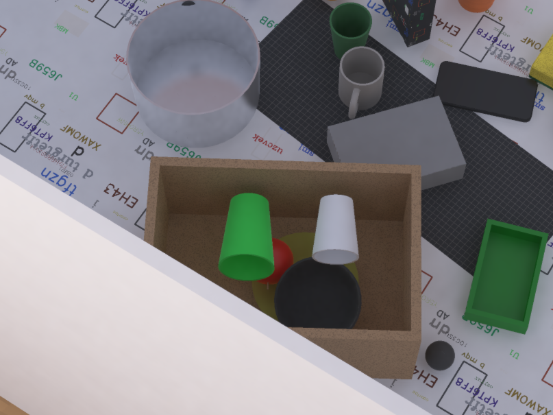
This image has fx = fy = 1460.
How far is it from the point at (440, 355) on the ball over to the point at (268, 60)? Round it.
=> 2 ft
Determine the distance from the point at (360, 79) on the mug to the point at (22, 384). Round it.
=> 3 ft
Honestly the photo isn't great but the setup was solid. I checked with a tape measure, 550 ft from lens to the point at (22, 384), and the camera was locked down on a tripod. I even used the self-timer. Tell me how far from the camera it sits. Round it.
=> That 550 ft doesn't fit this picture. I'd estimate 9 ft.
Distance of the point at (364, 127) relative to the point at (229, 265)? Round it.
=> 1 ft
